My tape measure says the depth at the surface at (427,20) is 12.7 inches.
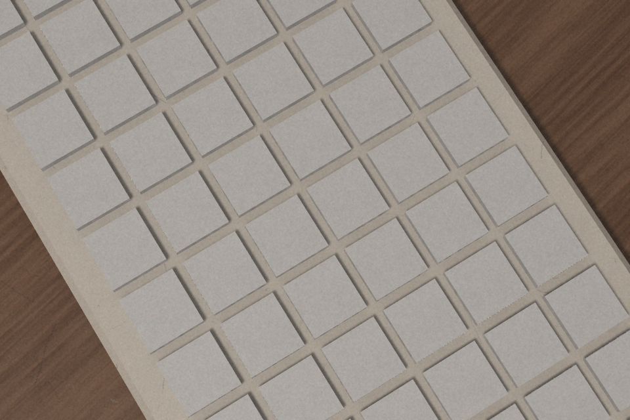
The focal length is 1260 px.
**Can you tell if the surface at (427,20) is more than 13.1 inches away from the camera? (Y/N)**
N

